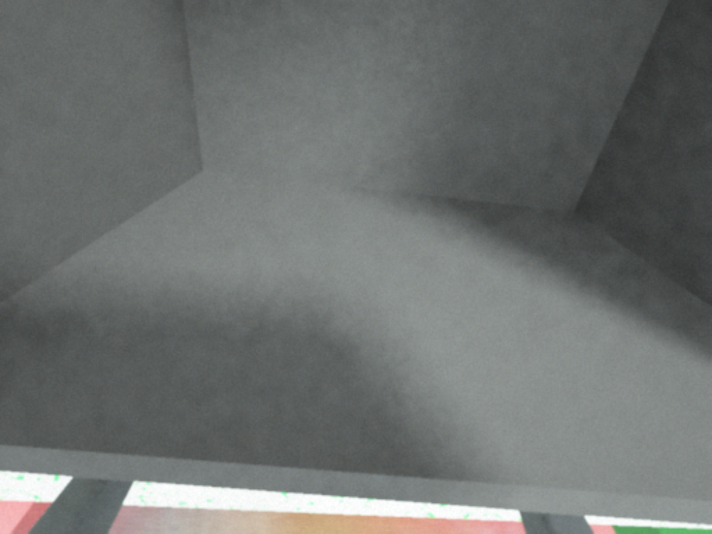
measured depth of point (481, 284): 6.2 centimeters
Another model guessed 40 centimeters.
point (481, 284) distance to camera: 6.2 centimeters
